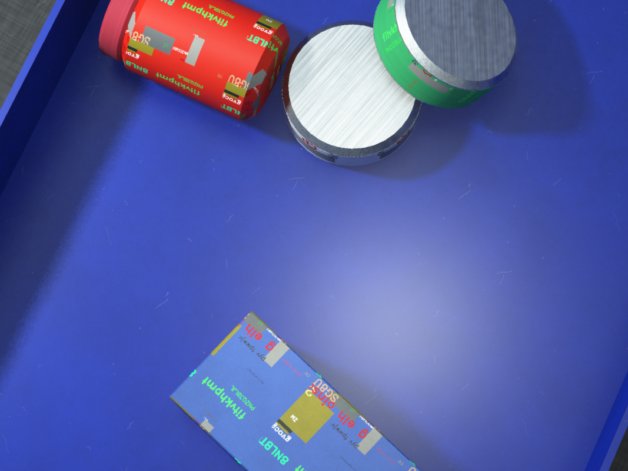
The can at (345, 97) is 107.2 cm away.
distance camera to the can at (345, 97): 107.2 cm
